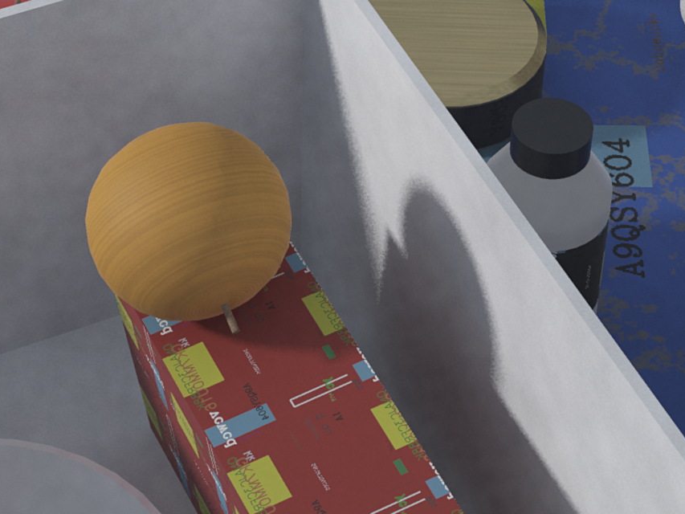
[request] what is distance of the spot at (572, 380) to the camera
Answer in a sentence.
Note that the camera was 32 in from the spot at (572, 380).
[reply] Relative to the camera, the spot at (572, 380) sits at a depth of 32 in.
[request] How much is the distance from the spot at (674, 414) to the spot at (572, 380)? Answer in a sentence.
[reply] The vector from the spot at (674, 414) to the spot at (572, 380) has a length of 7.2 in.
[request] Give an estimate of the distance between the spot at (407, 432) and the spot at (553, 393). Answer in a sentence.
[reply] The segment joining the spot at (407, 432) and the spot at (553, 393) has a length of 1.9 in.
